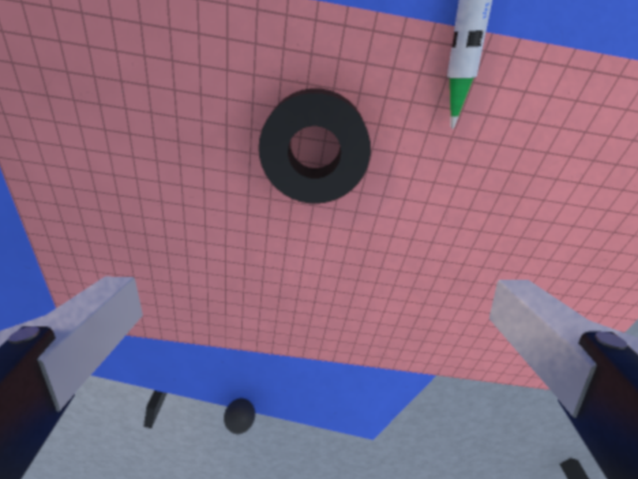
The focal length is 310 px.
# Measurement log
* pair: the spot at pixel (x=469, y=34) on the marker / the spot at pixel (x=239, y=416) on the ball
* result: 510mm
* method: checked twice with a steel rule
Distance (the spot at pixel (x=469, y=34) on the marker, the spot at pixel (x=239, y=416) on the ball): 510mm.
